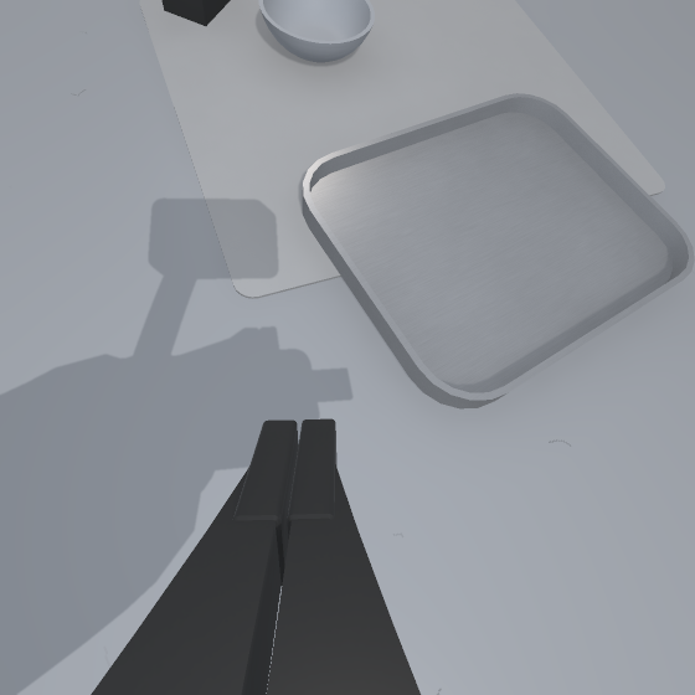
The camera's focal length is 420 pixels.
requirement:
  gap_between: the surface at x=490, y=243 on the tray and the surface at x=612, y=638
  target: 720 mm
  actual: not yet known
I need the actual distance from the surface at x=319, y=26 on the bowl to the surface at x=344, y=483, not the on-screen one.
331 mm
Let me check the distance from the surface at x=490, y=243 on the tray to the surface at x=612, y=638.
206 mm
